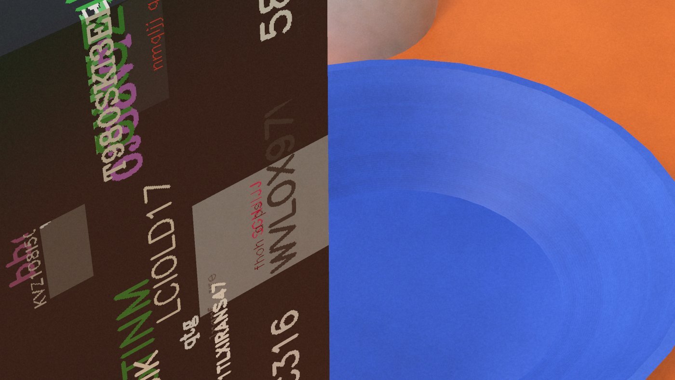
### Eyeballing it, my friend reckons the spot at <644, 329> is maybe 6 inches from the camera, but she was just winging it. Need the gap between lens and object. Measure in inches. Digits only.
17

